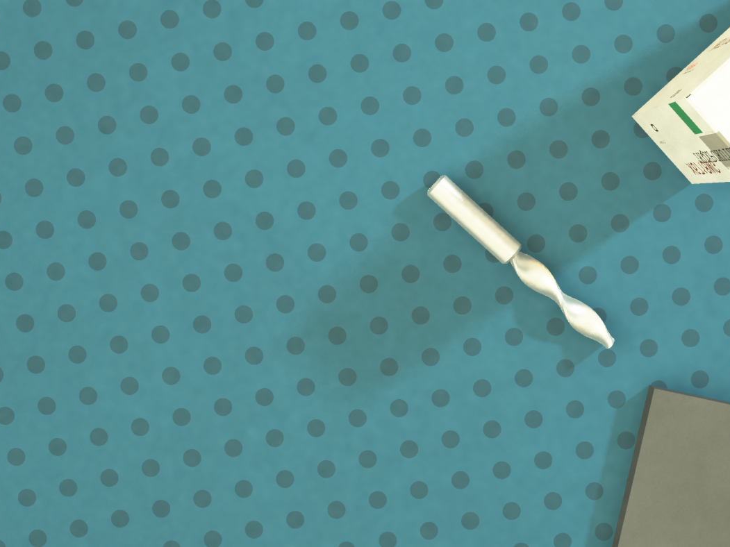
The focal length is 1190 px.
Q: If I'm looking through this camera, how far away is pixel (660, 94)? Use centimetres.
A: about 37.6 centimeters
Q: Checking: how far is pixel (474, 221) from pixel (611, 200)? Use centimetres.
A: about 4.7 centimeters
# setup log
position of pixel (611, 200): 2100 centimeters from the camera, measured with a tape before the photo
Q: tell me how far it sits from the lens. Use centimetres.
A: About 39.1 centimeters, going by the photo. Is 2100 centimeters a typo?
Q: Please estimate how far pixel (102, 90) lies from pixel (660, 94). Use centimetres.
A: about 18 centimeters
